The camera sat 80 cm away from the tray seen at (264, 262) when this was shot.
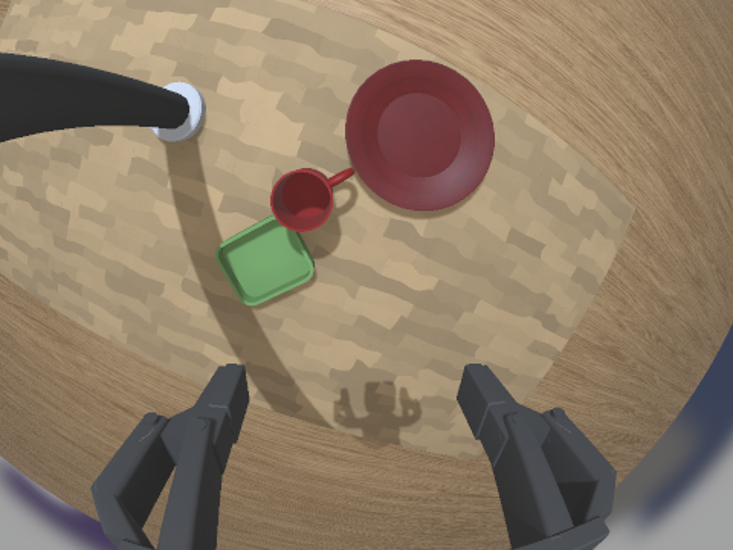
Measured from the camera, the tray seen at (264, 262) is 80 cm away.
